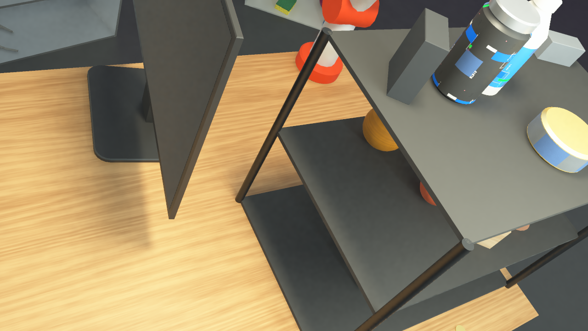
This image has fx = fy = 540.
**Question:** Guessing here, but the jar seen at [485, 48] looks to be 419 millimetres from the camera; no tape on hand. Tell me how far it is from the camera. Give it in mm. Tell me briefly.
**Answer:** It's roughly 618 millimetres from the lens.

